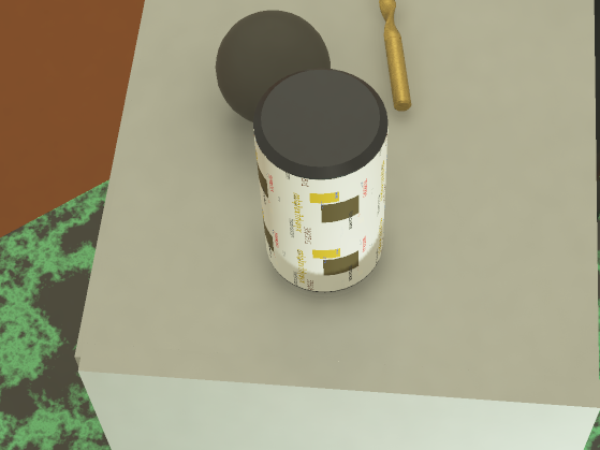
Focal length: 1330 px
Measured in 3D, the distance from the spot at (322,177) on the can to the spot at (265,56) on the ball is 13 cm.
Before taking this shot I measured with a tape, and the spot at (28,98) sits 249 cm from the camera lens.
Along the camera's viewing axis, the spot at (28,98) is 249 cm out.
